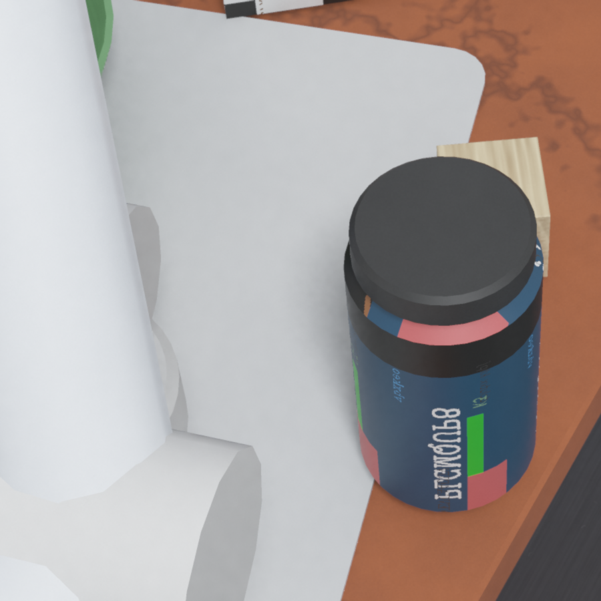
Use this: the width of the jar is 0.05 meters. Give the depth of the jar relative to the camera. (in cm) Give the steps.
Actual span ≈ 5.0 cm (your figure)
Edges: (350, 334), (540, 334)
Span in the image = 540 - 350 = 190 px
Focal length ≈ 1950 px
Depth = focal length × actual span / span in the image = 1950 × 5.0 / 190 = 51.3 cm
